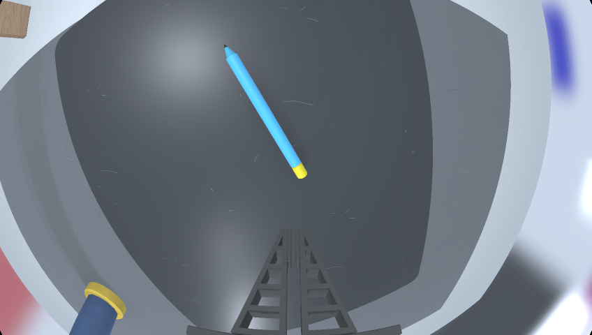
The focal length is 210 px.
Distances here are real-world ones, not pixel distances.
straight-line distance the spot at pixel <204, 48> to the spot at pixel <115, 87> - 0.103m
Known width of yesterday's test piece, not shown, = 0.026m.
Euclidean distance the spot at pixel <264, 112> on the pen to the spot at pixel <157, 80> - 0.11m
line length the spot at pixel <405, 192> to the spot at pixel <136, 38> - 0.355m
